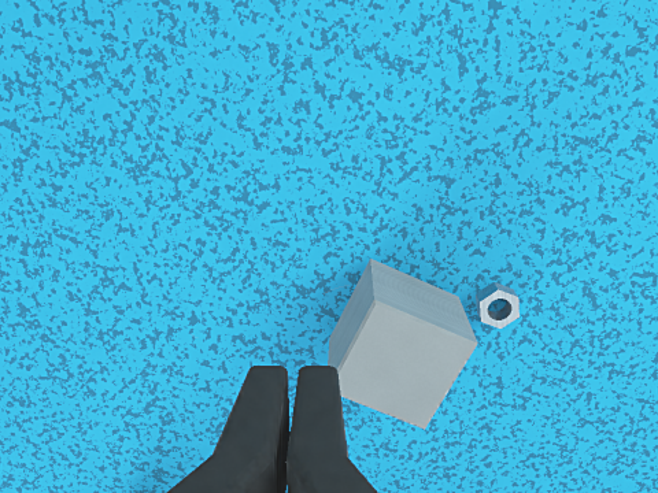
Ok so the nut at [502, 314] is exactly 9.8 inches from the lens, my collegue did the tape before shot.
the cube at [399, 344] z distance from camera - 8.3 inches
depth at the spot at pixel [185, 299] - 10.1 inches
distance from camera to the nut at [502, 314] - 9.8 inches
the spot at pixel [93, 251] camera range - 9.8 inches
